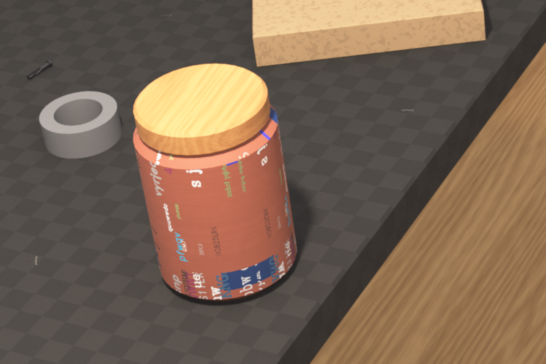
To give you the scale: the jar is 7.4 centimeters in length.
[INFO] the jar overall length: 7.4 centimeters
